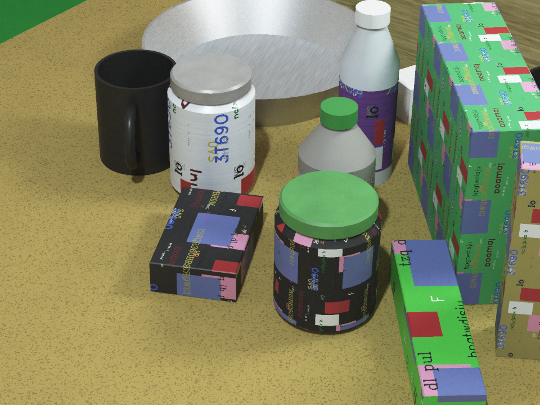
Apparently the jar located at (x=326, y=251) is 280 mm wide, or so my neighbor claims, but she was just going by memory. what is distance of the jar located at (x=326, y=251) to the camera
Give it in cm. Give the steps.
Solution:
True size ≈ 8.1 cm
Opposite edges: (274, 250), (379, 252)
Size in pixels = √((379 - 274)² + (252 - 250)²) = 105 px
Focal length ≈ 1360 px
Depth = focal length · true size / size in pixels = 1360 · 8.1 / 105 = 104.9 cm
